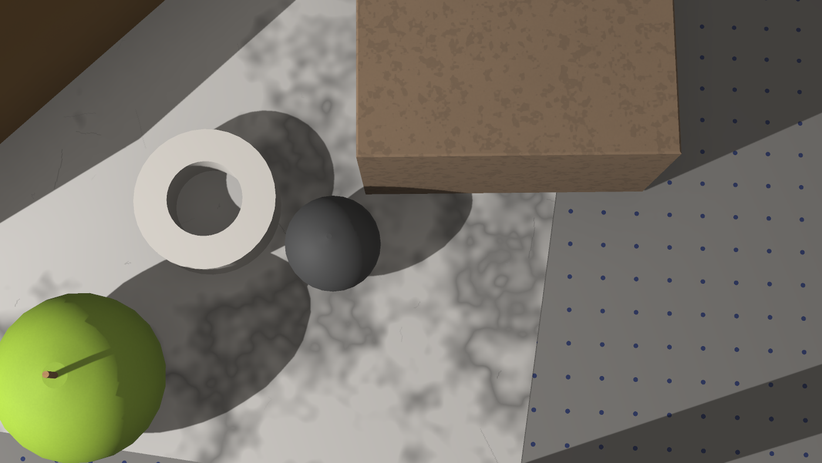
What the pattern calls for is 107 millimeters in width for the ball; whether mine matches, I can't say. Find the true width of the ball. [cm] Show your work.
Depth ≈ 44.9 cm
Endpoints: (299, 277), (366, 209)
Apparent span = √((366 − 299)² + (277 − 209)²) = 95 px
Focal length ≈ 1100 px
Physical span = depth × apparent span ÷ focal length = 44.9 × 95 ÷ 1100 = 3.9 cm
